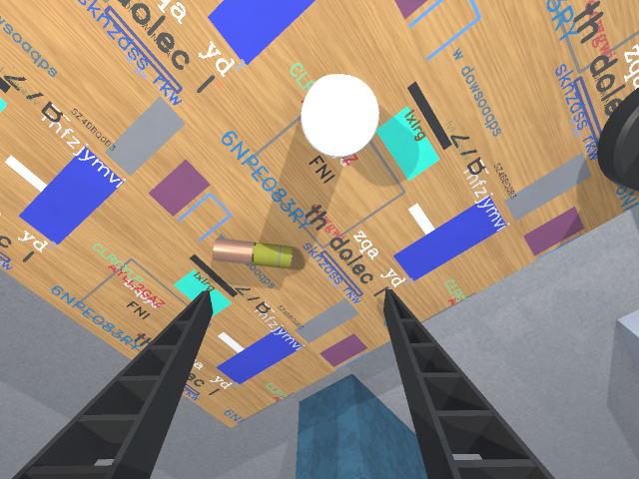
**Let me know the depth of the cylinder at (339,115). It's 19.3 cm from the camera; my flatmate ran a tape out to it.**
It's 19.3 cm away.

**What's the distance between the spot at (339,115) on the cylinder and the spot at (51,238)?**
I get 29.3 cm.

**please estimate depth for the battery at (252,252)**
That's 29.1 cm.

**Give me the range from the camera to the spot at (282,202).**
The depth is 29 cm.

